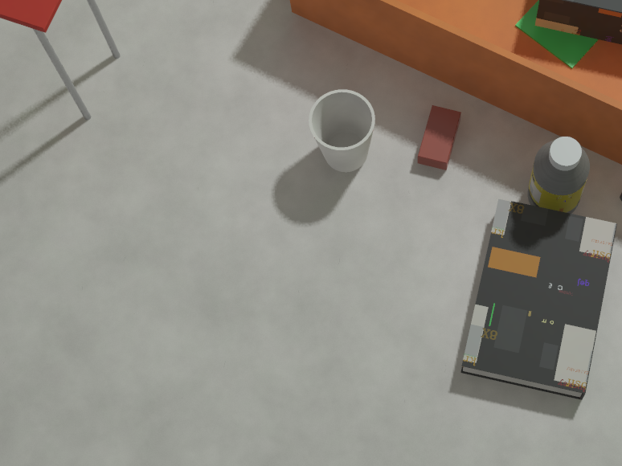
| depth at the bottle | 1.28m. |
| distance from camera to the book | 1.31m. |
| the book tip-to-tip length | 0.18m. |
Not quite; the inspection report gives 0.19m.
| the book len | 0.19m. |
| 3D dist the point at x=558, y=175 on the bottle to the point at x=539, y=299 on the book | 0.13m. |
